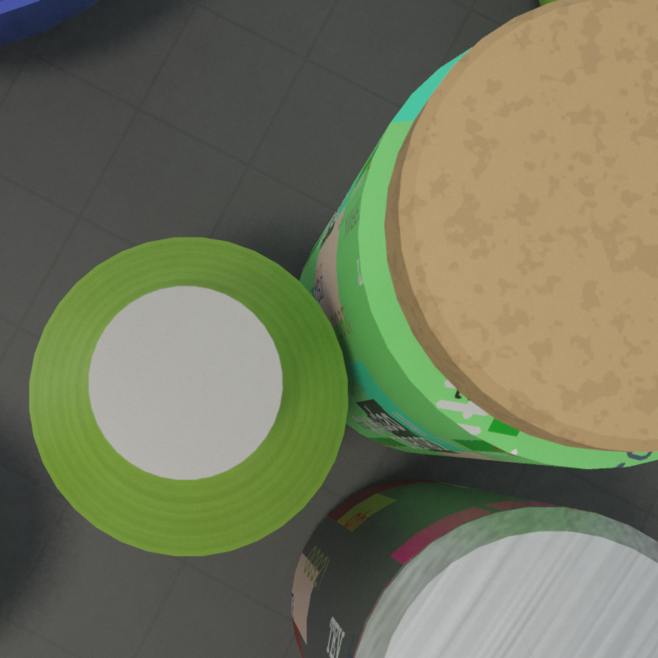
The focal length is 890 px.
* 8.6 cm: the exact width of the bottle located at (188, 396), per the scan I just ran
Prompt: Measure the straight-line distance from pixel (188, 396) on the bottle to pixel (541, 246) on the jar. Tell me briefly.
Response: 8.3 cm

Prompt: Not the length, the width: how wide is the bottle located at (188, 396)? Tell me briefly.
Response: Based on your figure, 8.6 cm.

